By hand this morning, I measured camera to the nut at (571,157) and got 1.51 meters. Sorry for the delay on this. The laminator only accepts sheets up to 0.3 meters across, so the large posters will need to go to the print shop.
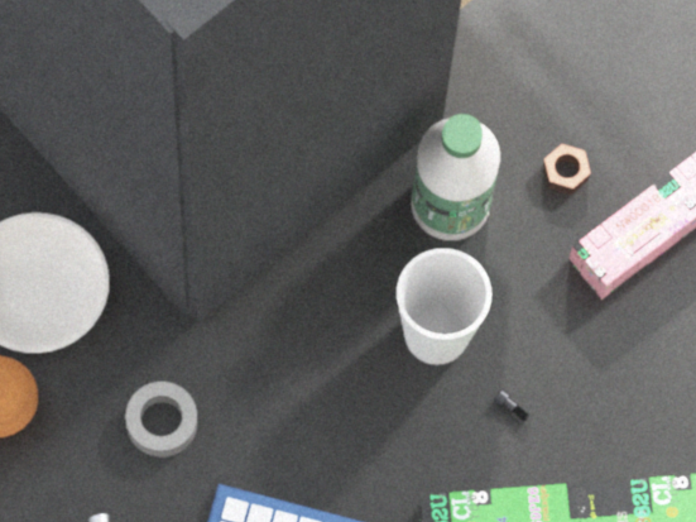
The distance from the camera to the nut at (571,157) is 1.51 meters.
